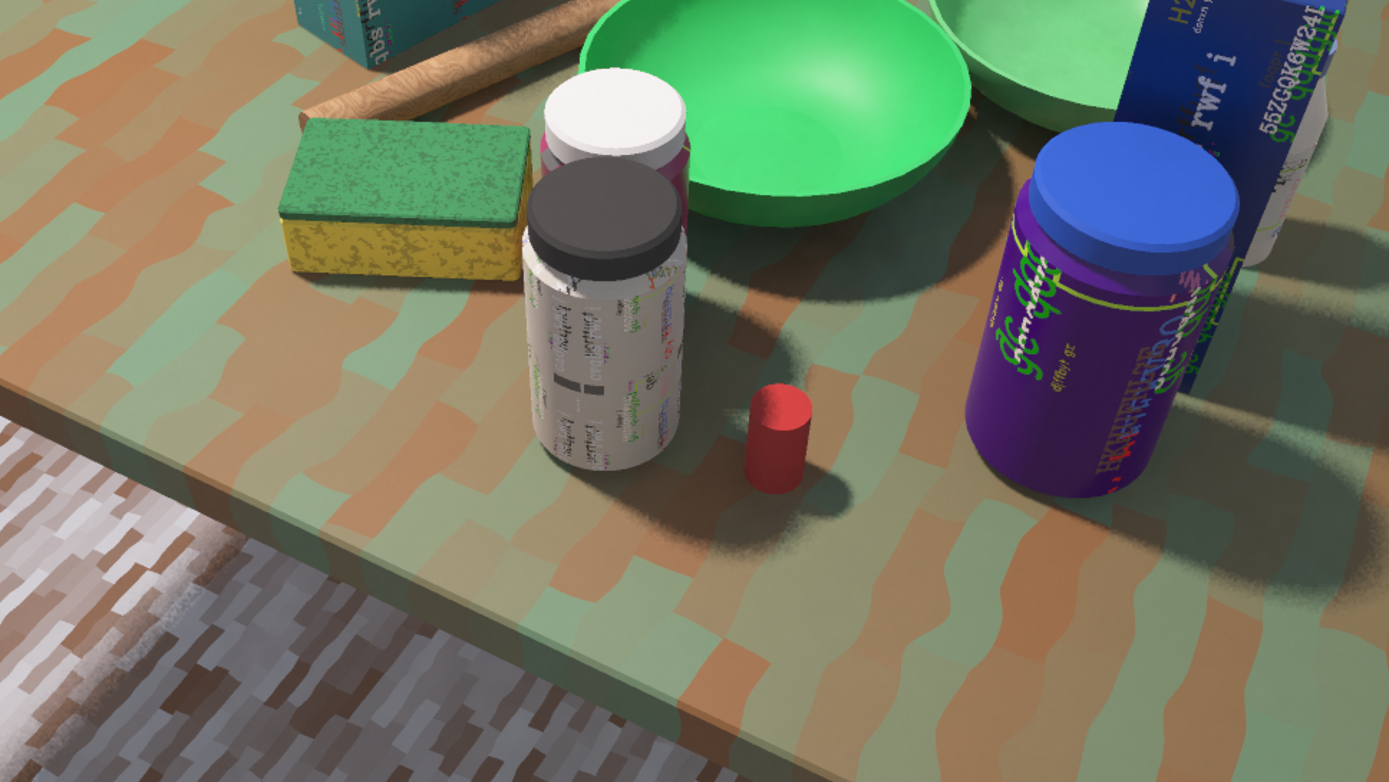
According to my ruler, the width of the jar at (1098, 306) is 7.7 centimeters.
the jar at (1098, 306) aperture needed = 7.7 centimeters
